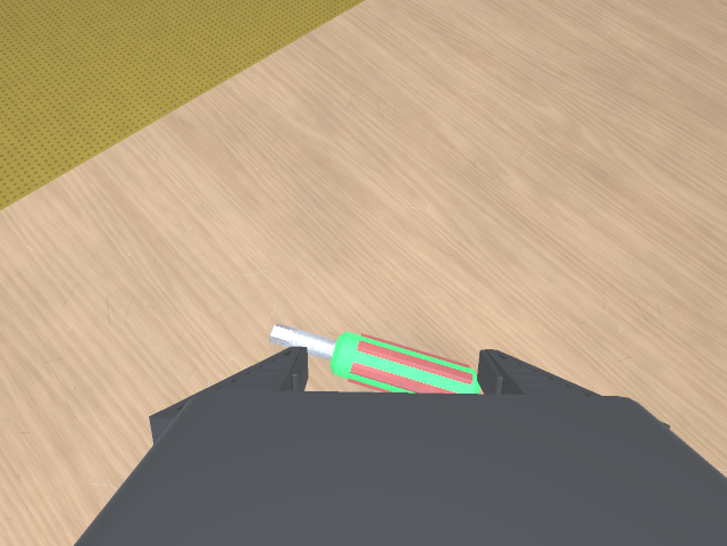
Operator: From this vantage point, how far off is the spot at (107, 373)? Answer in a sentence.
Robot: The spot at (107, 373) sits about 173 millimetres away.
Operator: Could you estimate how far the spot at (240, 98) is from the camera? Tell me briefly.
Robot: 247 millimetres, roughly.
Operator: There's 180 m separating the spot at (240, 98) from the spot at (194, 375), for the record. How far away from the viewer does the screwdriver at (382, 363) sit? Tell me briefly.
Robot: Roughly 162 millimetres from the viewpoint.
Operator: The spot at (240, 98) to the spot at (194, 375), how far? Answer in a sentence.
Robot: Roughly 183 millimetres. The 180 m figure must have the wrong number or unit.
